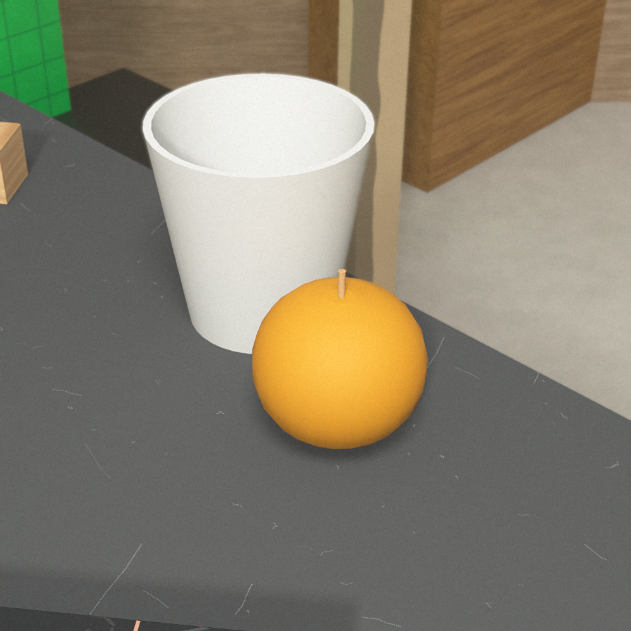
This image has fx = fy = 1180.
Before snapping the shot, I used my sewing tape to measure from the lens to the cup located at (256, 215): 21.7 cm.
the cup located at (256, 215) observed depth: 21.7 cm.
